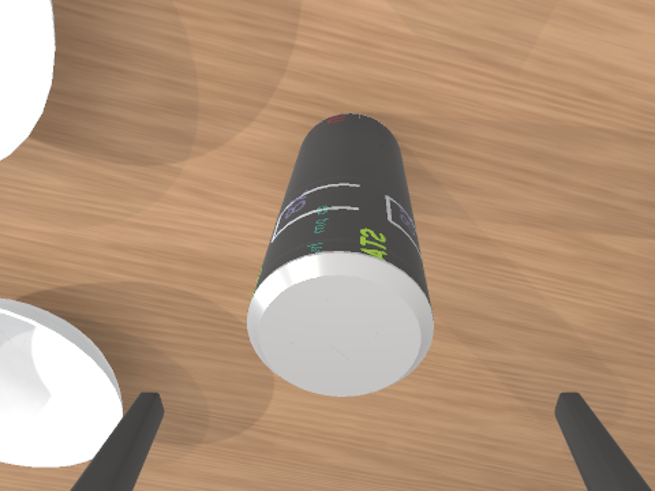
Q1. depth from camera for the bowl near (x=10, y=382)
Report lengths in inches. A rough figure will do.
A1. 14 inches

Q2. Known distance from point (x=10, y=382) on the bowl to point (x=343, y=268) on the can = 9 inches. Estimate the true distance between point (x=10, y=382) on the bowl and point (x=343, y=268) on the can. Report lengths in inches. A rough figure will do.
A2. 9 inches

